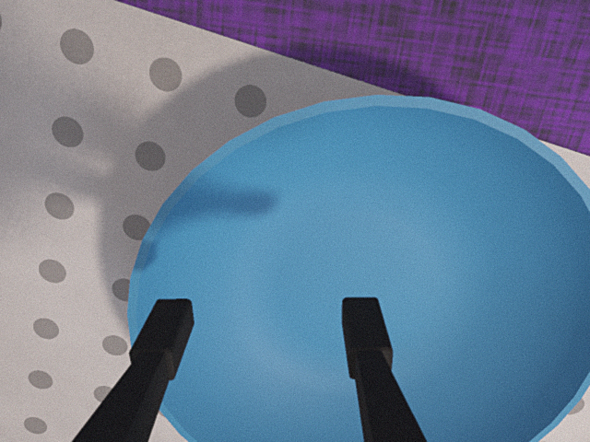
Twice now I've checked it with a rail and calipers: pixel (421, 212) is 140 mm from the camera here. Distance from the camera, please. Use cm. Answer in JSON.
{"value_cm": 14}
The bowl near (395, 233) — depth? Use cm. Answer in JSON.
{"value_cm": 14.3}
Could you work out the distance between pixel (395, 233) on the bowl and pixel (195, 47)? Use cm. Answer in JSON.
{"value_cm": 8.1}
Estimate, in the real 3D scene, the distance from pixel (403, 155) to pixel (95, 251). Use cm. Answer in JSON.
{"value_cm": 10.4}
